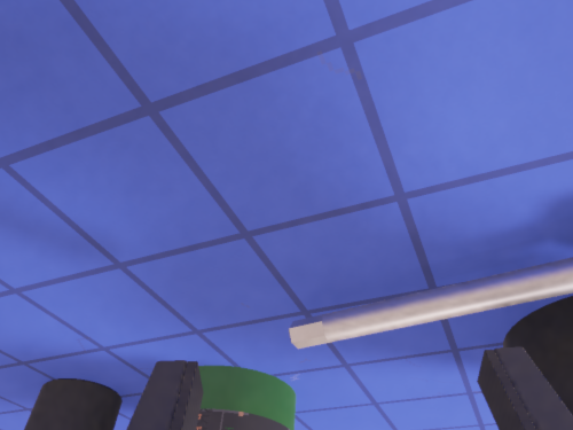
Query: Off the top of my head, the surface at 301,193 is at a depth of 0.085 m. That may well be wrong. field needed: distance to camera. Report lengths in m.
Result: 0.096
